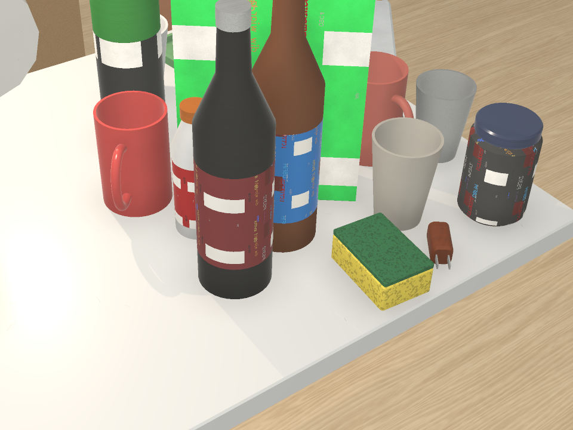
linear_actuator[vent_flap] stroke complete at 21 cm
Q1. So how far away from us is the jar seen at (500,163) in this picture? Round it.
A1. around 96 cm

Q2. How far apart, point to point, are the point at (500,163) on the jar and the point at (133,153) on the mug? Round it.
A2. around 38 cm

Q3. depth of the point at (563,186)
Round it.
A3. around 258 cm

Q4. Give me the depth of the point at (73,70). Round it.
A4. around 125 cm

